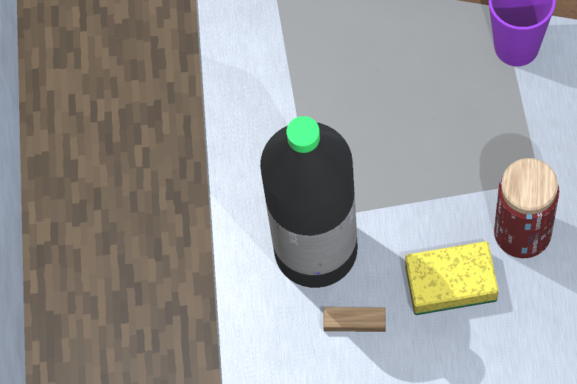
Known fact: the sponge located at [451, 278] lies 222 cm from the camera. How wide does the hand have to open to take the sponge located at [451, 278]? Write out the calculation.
Depth ≈ 222.0 cm (from the question)
Endpoints: (446, 248), (456, 307)
Size in the image = sqrt((456 - 446)^2 + (307 - 248)^2) = 60 px
Focal length ≈ 2100 px
True size = depth * size in the image / focal length = 222.0 * 60 / 2100 = 6.3 cm
